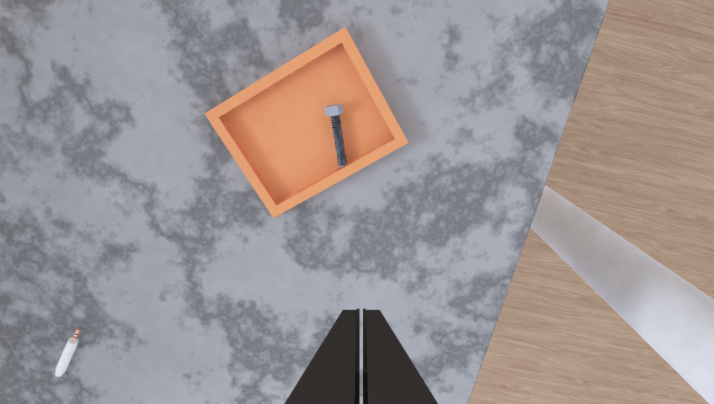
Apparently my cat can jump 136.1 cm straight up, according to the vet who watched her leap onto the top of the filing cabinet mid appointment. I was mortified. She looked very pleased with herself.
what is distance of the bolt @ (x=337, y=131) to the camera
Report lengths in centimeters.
35.9 cm
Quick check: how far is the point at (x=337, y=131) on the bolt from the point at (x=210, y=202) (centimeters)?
12.4 cm
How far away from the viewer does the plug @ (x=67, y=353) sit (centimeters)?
42.4 cm
